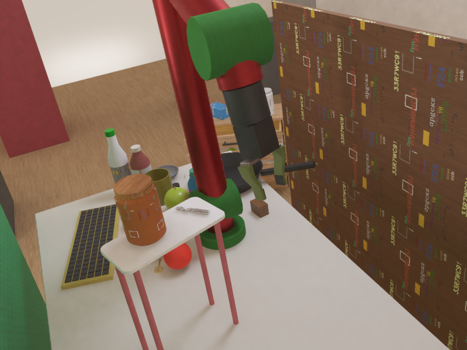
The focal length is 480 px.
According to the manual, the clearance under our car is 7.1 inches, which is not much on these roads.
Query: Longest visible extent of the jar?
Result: Probably 5 inches.
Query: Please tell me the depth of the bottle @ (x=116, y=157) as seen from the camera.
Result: I'd estimate 59.5 inches.
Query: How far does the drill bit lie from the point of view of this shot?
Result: I'd estimate 36.2 inches.
